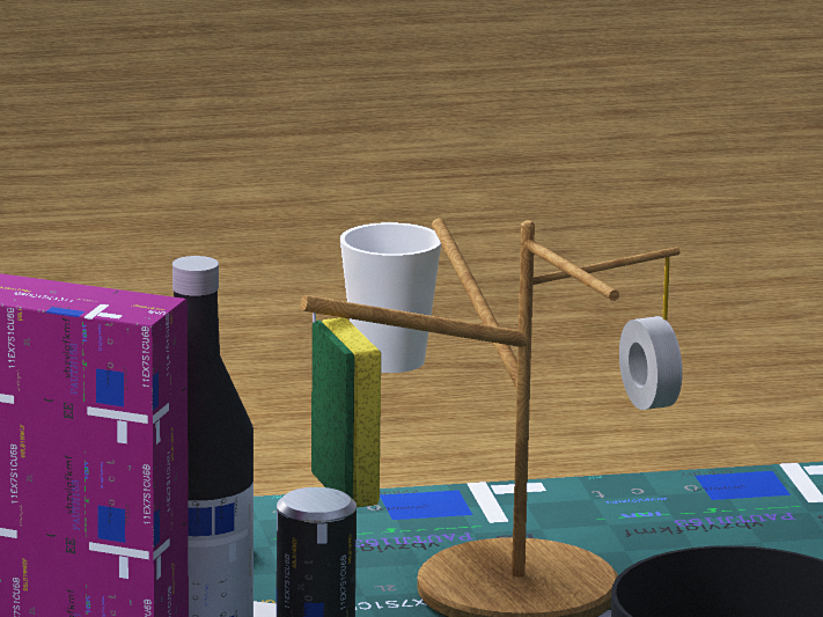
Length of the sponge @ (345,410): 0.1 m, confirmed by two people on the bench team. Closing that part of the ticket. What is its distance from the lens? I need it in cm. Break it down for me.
Actual span = 10.0 cm (your figure)
Edges: (344, 492), (347, 318)
Span in the image = √((347 − 344)² + (492 − 318)²) = 174 px
Focal length ≈ 4280 px
Distance = focal length × actual span ÷ span in the image = 4280 × 10.0 ÷ 174 = 246.0 cm
